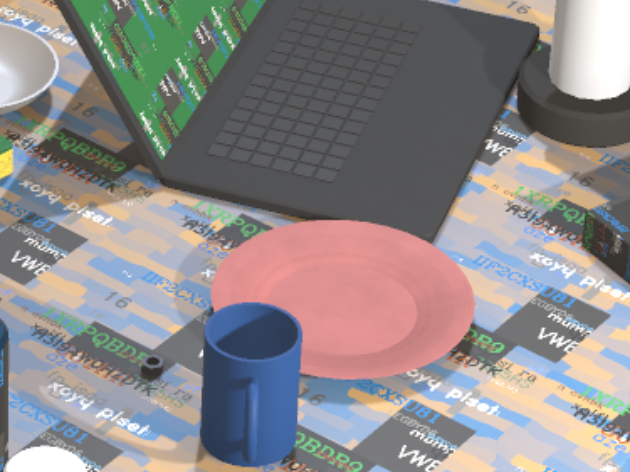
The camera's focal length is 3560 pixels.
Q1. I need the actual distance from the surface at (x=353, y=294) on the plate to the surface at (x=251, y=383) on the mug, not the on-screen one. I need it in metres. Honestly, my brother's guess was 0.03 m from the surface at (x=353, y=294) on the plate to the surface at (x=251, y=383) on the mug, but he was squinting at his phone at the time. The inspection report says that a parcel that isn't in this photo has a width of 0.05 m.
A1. Roughly 0.25 m

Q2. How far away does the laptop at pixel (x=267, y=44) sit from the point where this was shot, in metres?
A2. Roughly 3.13 m

